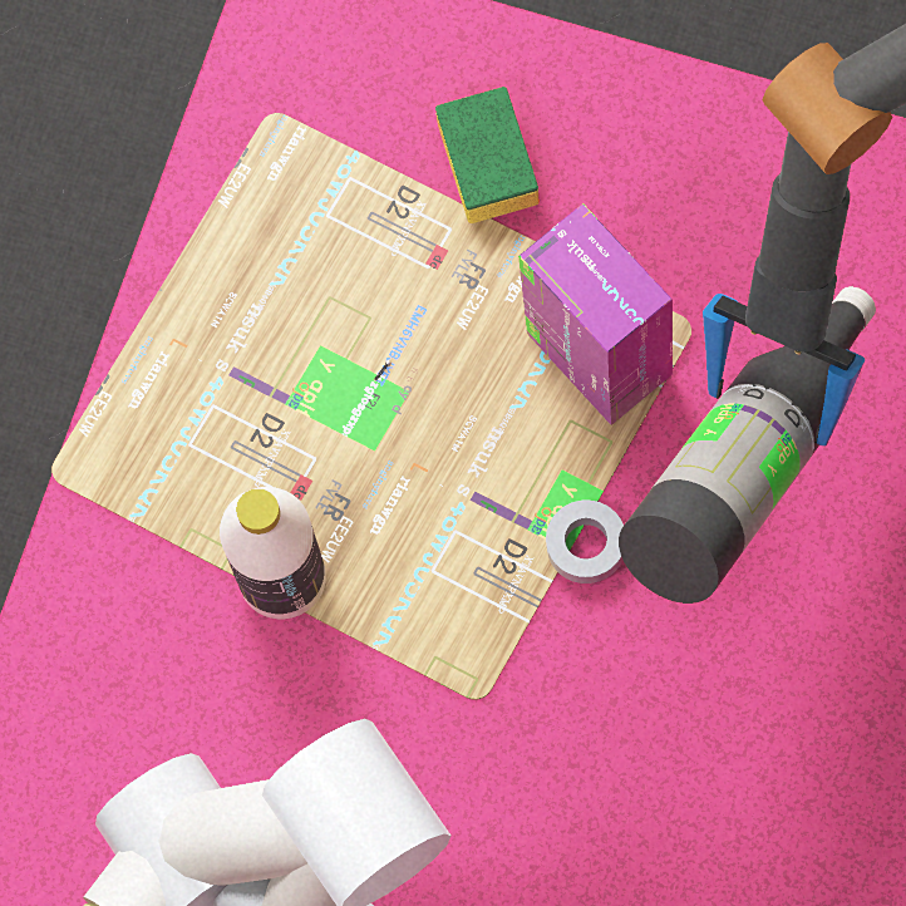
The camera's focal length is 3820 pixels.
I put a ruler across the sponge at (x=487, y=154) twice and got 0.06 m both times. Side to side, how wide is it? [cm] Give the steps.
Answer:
Physical size: about 6.0 cm, as given
No estimate is needed, so the answer is 6.0 cm.
